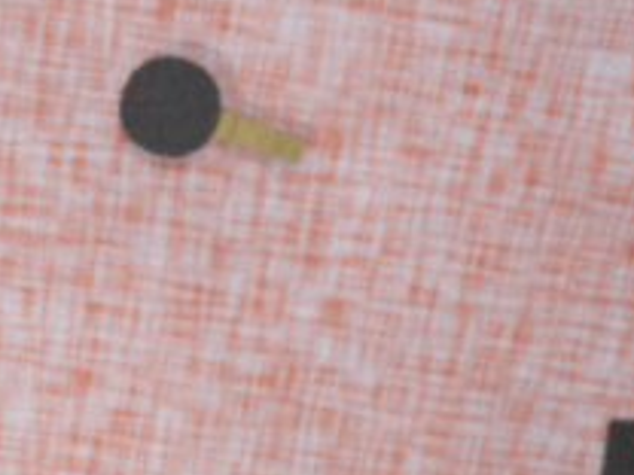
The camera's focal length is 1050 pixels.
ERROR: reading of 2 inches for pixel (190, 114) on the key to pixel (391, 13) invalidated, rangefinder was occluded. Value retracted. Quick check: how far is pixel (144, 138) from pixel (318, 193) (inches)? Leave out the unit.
2
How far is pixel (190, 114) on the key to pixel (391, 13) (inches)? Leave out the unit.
2.3
